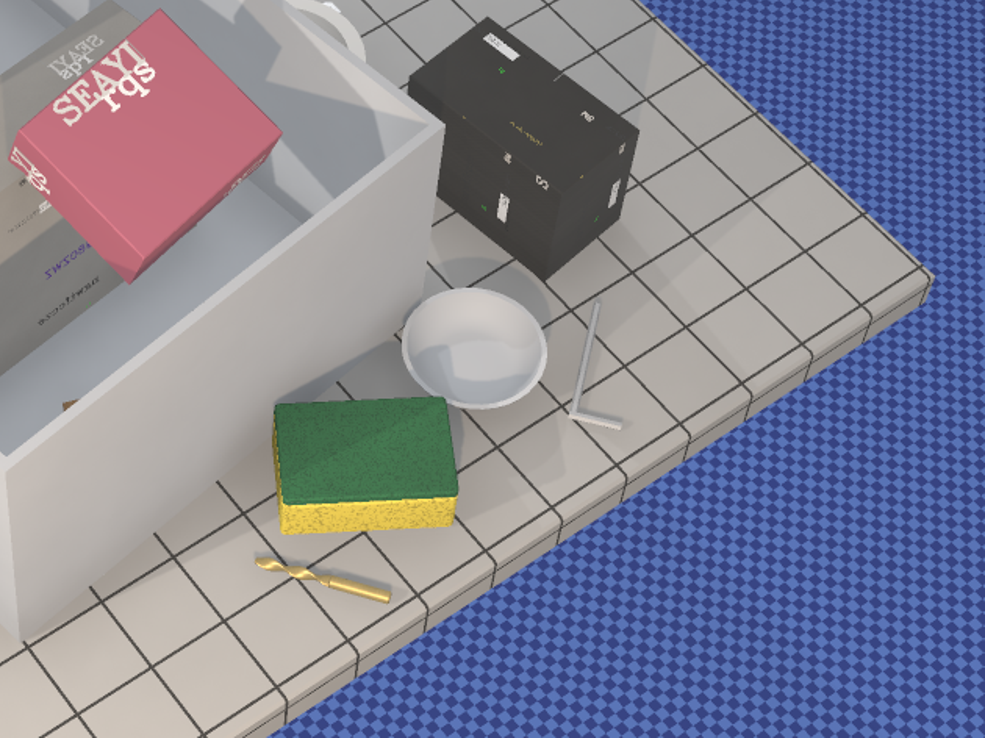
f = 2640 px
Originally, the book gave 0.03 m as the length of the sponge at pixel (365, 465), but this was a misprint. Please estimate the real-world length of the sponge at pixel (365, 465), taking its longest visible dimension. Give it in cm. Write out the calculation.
Depth ≈ 138.1 cm
Edges: (275, 469), (454, 460)
Span in pixels = √((454 − 275)² + (469 − 460)²) = 179 px
Actual span = depth × span in pixels / focal length = 138.1 × 179 / 2640 = 9.4 cm
